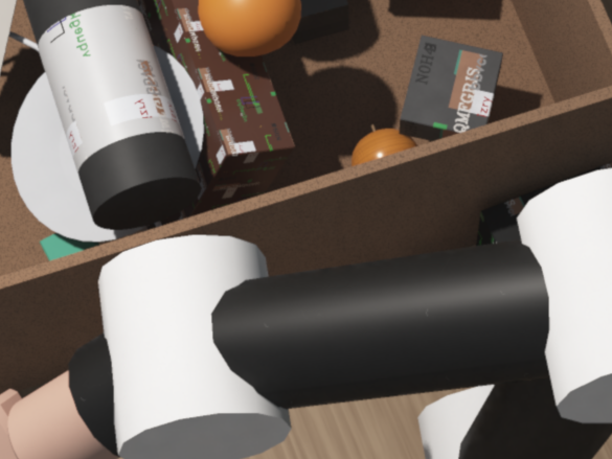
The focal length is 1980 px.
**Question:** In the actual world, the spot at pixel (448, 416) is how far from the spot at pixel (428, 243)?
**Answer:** roughly 0.25 metres

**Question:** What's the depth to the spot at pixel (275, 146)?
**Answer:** roughly 1.59 metres

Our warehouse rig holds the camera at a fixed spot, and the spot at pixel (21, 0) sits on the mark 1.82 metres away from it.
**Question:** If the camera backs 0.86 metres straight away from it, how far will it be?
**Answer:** 2.68 metres

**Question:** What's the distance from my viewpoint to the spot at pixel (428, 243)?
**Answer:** roughly 1.68 metres

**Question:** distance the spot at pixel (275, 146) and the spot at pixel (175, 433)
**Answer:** roughly 0.42 metres

